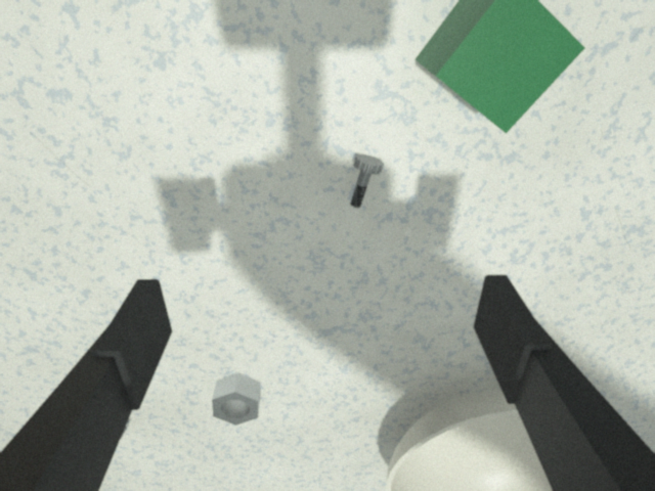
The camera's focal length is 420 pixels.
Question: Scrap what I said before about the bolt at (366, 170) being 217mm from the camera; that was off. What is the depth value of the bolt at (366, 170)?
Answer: 169mm.

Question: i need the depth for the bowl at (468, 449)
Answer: 286mm.

